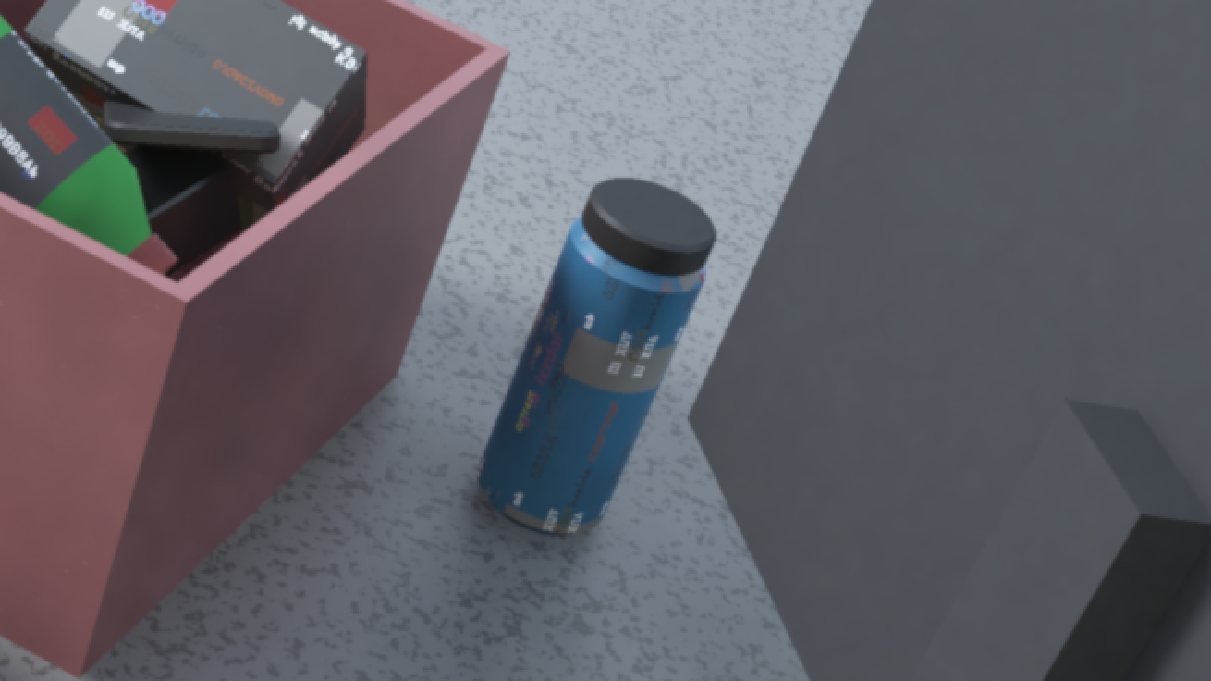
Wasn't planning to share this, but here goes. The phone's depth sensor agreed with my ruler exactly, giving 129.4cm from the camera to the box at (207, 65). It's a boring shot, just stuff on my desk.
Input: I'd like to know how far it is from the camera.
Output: 129.4cm
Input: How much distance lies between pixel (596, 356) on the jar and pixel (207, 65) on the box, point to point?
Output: 25.4cm
